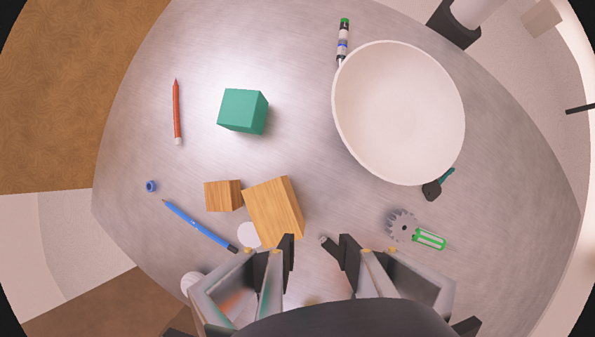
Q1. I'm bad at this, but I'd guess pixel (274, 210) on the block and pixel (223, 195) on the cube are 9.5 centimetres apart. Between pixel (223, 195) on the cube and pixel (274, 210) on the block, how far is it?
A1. Roughly 6.1 centimetres.

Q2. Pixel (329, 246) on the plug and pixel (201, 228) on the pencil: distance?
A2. Roughly 15.9 centimetres.

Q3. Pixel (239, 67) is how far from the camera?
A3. Roughly 22.7 centimetres.

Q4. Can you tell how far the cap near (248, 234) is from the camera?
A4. Roughly 19.8 centimetres.

